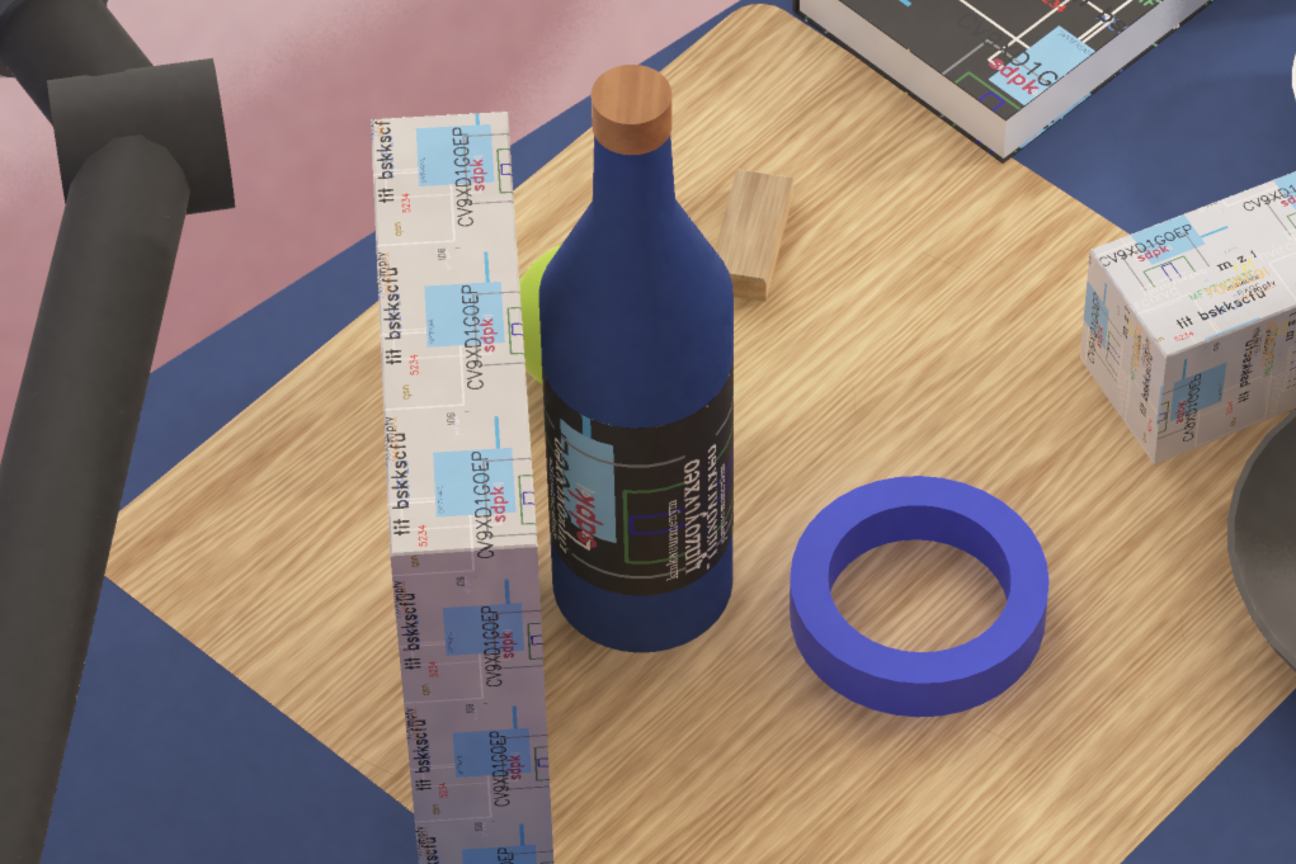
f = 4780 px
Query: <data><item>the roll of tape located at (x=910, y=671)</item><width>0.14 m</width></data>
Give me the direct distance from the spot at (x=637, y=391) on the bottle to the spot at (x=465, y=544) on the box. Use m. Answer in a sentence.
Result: It comes to 0.26 m.
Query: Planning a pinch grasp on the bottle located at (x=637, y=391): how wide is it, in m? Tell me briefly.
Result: 0.1 m wide.
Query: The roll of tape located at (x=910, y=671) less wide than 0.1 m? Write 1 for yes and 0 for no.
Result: 0
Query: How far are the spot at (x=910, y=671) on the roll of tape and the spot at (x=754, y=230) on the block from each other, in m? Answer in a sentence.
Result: It comes to 0.33 m.
